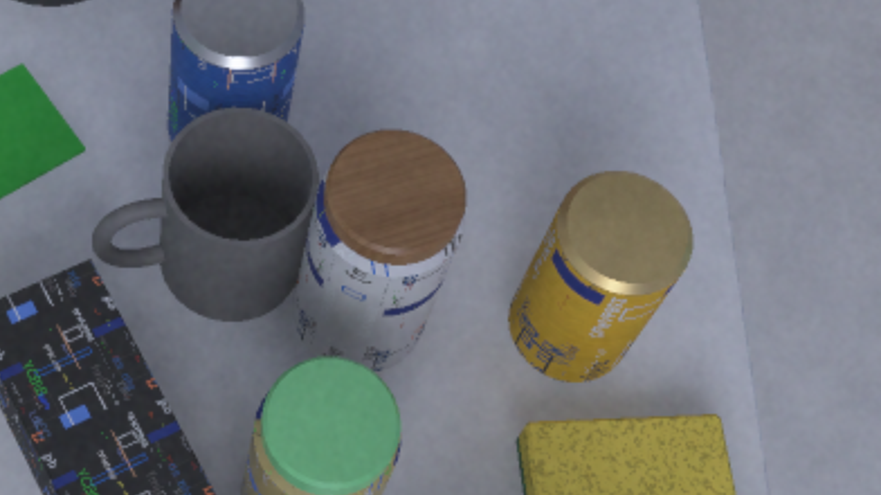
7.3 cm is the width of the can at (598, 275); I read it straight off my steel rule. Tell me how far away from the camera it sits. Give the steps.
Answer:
Physical size = 7.3 cm (as stated)
Edge pixels: (541, 246), (656, 308)
Size in the image = sqrt((656 - 541)**2 + (308 - 246)**2) = 131 px
Focal length ~ 1660 px
Depth = focal length * physical size / size in the image = 1660 * 7.3 / 131 = 92.5 cm
